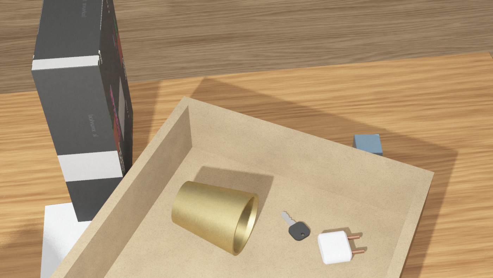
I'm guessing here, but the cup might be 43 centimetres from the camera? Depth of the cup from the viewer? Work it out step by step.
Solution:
Physical span ~ 5.8 cm
Edge pixels: (205, 239), (222, 187)
Span in pixels = sqrt((222 - 205)**2 + (239 - 187)**2) = 55 px
Focal length ~ 690 px
Distance = focal length * physical span / span in pixels = 690 * 5.8 / 55 = 72.8 cm
